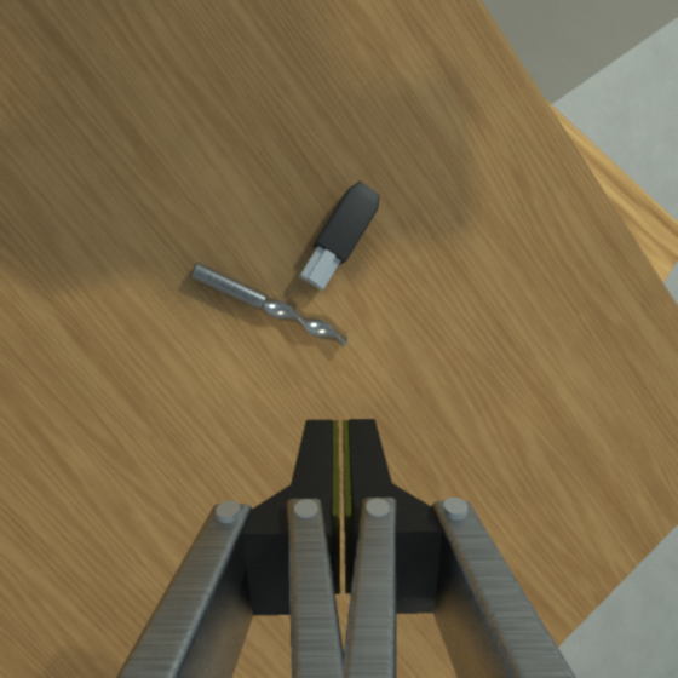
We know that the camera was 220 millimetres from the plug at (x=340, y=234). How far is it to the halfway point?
110 millimetres

